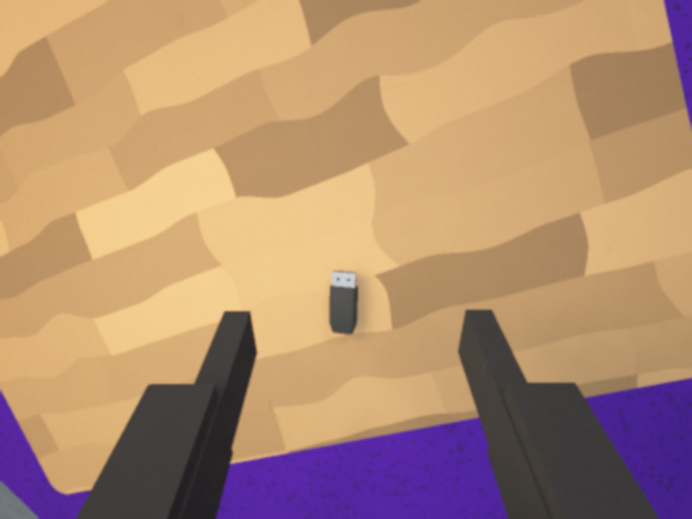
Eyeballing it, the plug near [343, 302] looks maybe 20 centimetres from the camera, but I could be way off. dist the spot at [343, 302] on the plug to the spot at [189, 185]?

The distance is about 12 centimetres.

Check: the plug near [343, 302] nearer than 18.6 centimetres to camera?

no

